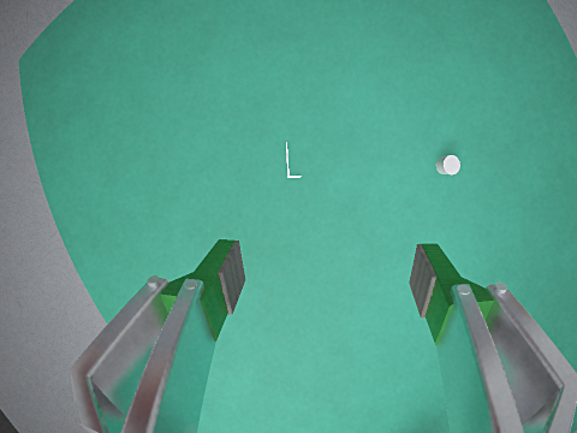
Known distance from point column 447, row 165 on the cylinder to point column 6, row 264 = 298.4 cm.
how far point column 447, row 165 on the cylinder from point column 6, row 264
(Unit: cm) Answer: 298.4
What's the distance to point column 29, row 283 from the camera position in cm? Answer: 160.7
